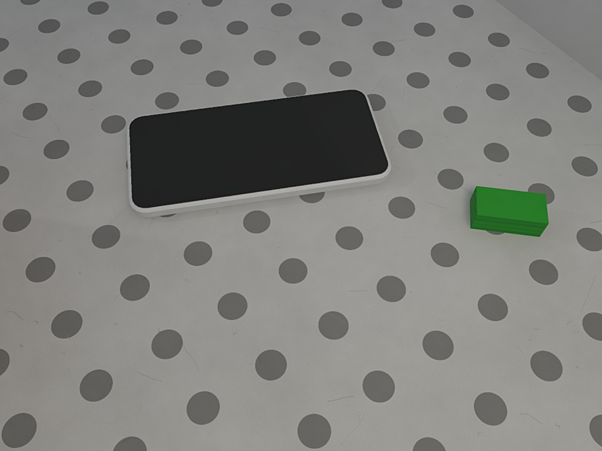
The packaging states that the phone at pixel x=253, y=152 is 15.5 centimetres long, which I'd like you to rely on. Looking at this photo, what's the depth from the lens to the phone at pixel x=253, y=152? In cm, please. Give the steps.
Real size = 15.5 cm (from the question)
Opposite edges: (128, 168), (380, 133)
Size in pixels = √((380 - 128)² + (168 - 133)²) = 254 px
Focal length ≈ 570 px
Depth = focal length · real size / size in pixels = 570 · 15.5 / 254 = 34.8 cm
